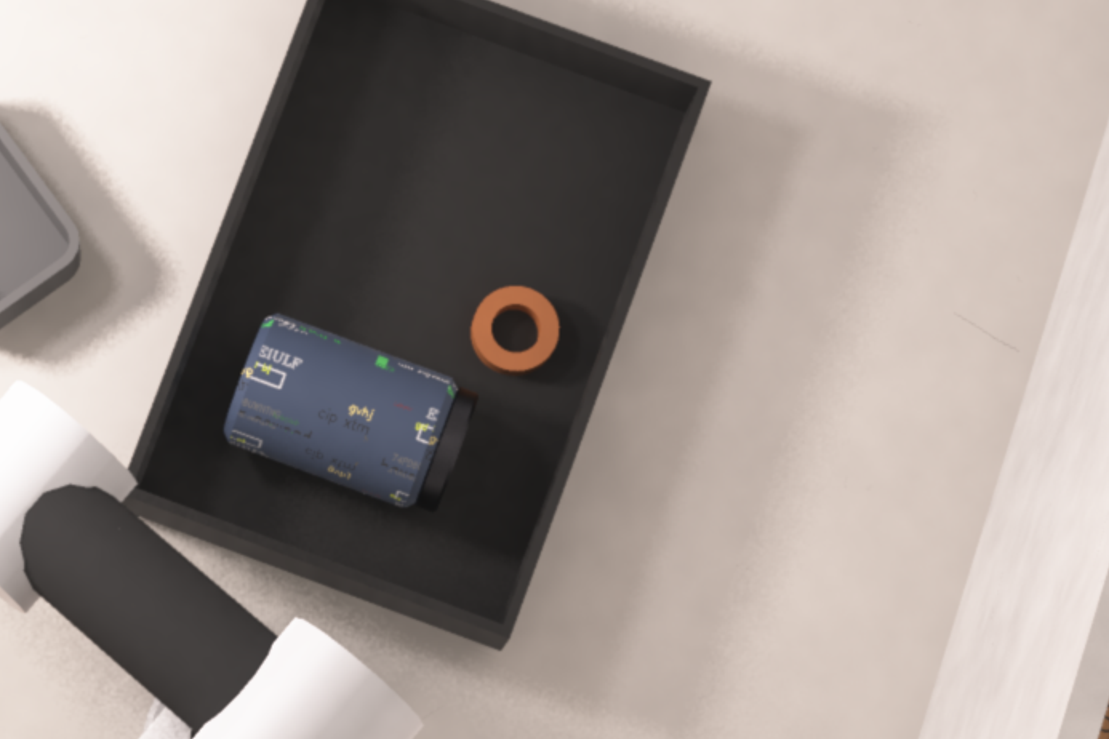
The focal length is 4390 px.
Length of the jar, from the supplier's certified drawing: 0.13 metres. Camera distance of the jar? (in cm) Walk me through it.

True size = 13.0 cm (as stated)
Edges: (242, 374), (458, 454)
Apparent size = sqrt((458 - 242)^2 + (454 - 374)^2) = 230 px
Distance from the camera = focal length * true size / apparent size = 4390 * 13.0 / 230 = 248.1 cm
